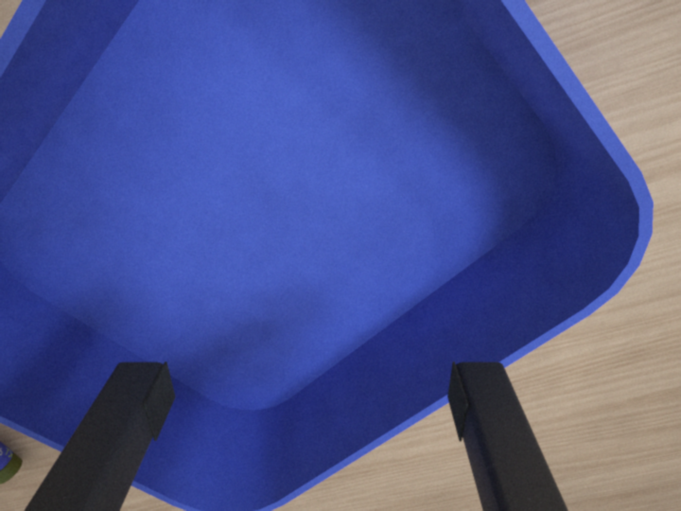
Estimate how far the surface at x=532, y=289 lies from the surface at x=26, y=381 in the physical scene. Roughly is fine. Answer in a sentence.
Taking depth into account, the surface at x=26, y=381 and the surface at x=532, y=289 are 9in apart.

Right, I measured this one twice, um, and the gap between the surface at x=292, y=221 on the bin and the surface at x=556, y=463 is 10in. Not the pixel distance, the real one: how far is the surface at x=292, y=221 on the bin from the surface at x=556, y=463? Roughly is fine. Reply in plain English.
Straight-line distance, the surface at x=292, y=221 on the bin to the surface at x=556, y=463: 10in.

